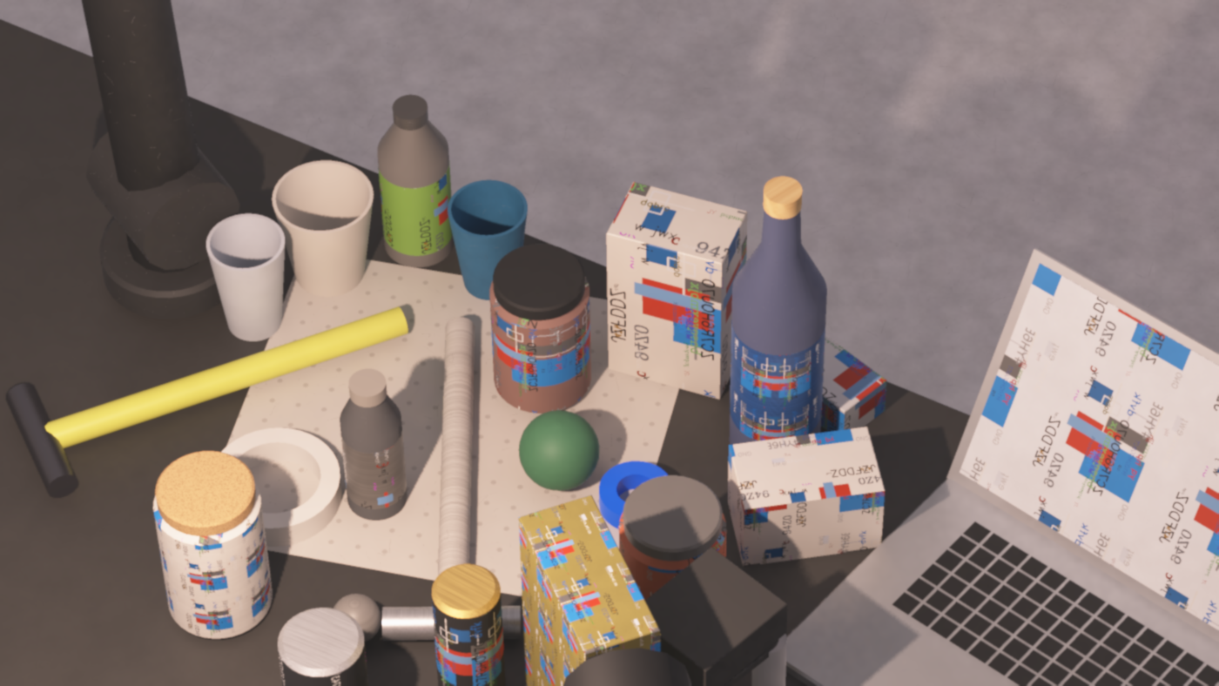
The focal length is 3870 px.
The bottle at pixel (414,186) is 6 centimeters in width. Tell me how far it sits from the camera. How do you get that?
Actual size: about 6.0 cm (from the question)
Edges: (380, 183), (450, 178)
Size in the image = sqrt((450 - 380)^2 + (183 - 178)^2) = 70 px
Distance from the camera = focal length * actual size / size in the image = 3870 * 6.0 / 70 = 331.7 cm
